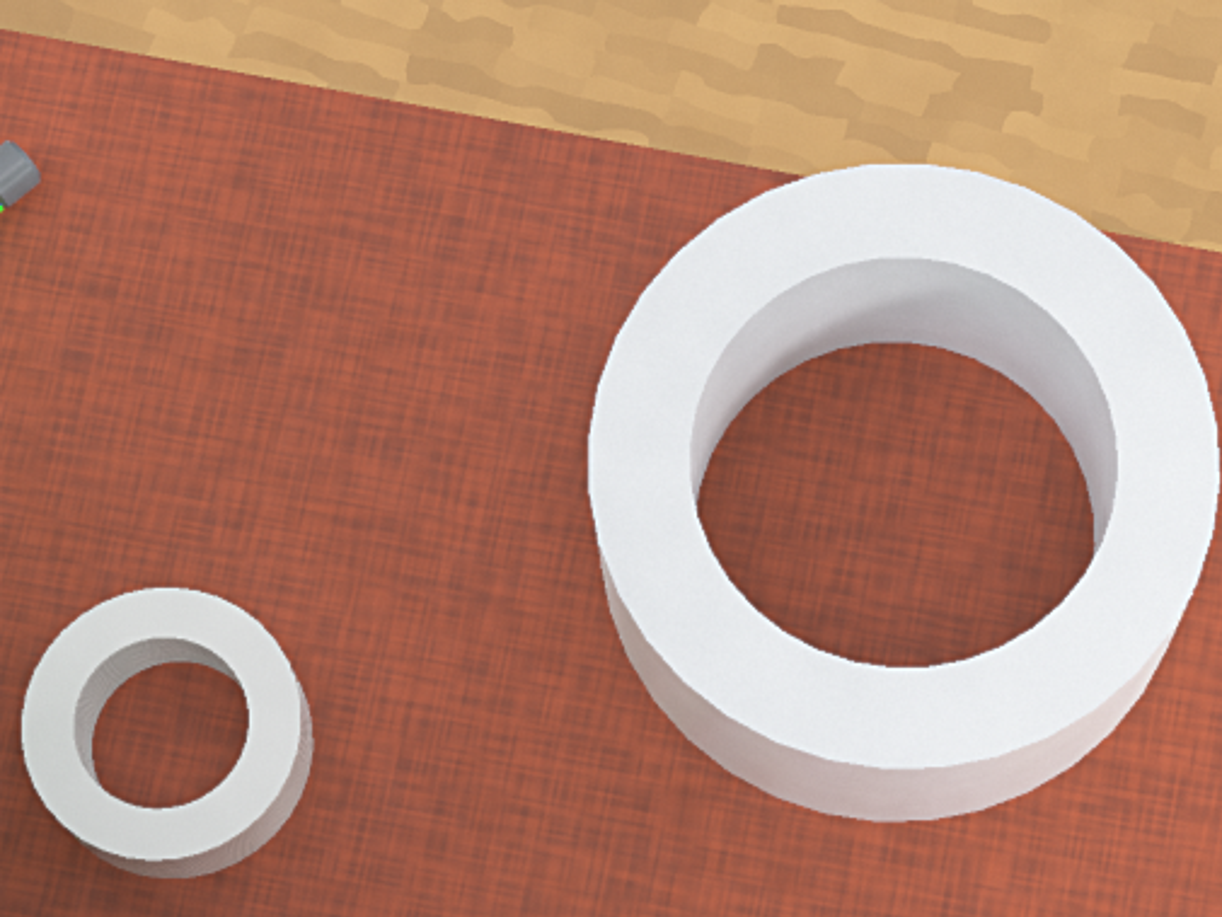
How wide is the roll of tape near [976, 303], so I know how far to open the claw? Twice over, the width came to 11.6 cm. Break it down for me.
True span ≈ 11.6 cm, as given
No estimate is needed, so the answer is 11.6 cm.
